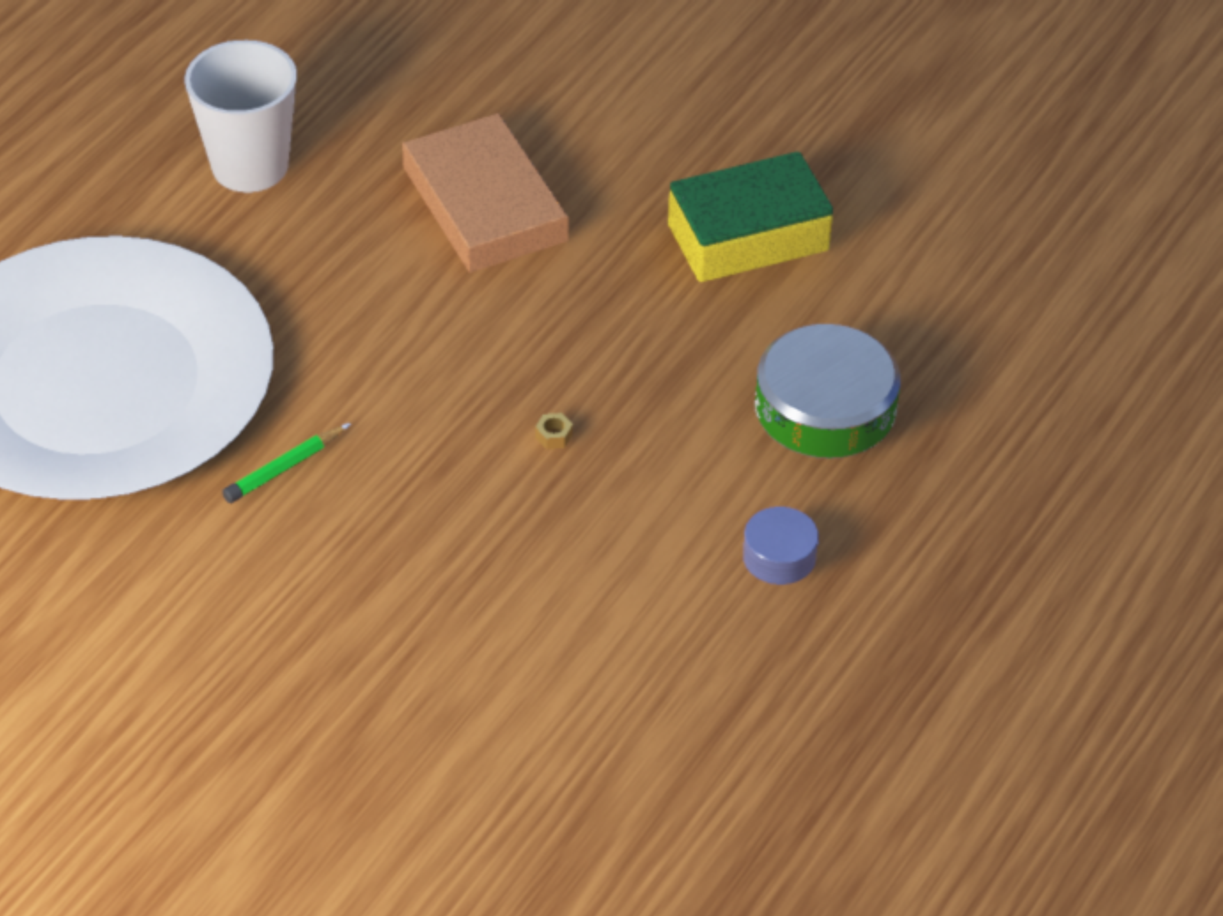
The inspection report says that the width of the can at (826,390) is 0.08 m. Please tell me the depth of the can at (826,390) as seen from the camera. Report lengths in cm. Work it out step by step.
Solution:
Physical size = 8.0 cm, as given
Edges: (757, 391), (899, 391)
Size in the image = 899 - 757 = 142 px
Focal length ≈ 2940 px
Depth = focal length * physical size / size in the image = 2940 * 8.0 / 142 = 165.6 cm
